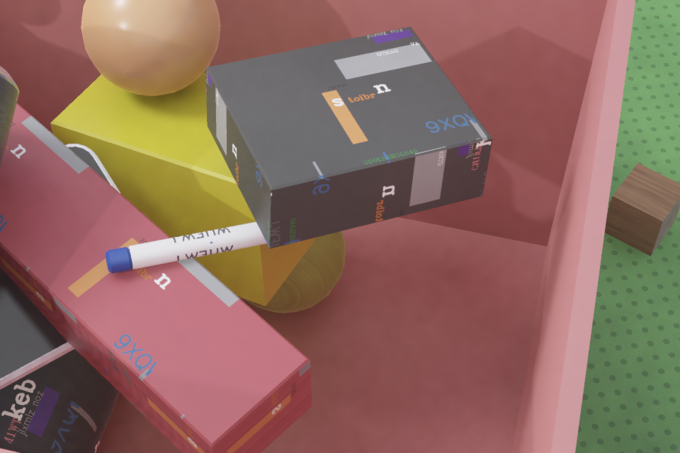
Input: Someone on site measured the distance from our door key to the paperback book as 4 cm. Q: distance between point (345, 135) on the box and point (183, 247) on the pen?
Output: 7 cm
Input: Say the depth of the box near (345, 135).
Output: 47 cm
